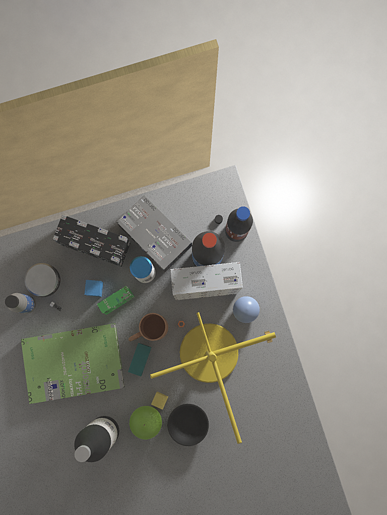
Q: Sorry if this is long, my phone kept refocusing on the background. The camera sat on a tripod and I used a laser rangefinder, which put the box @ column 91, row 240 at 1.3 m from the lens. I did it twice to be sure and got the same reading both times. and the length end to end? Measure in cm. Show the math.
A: Depth ~ 130.0 cm (given)
Opposite edges: (57, 228), (126, 253)
Size in pixels = sqrt((126 - 57)**2 + (253 - 228)**2) = 73 px
Focal length ~ 610 px
True size = depth * size in pixels / focal length = 130.0 * 73 / 610 = 15.6 cm
